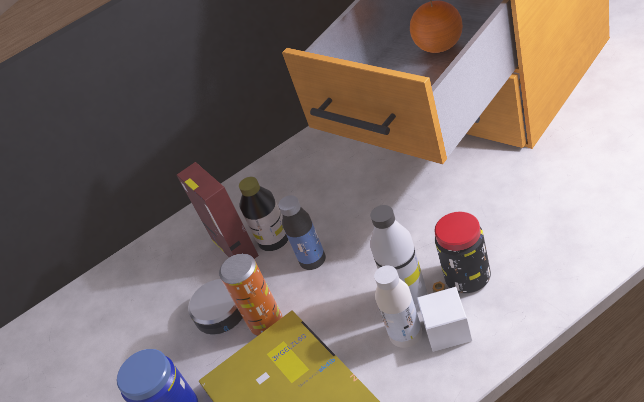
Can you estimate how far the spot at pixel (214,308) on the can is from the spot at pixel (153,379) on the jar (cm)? I get 18.3 centimetres.
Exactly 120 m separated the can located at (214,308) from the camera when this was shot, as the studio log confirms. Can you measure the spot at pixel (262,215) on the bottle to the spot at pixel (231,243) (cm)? Approximately 6.6 centimetres.
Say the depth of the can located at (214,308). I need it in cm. About 119 centimetres, going by the photo. Is 120 m a typo?
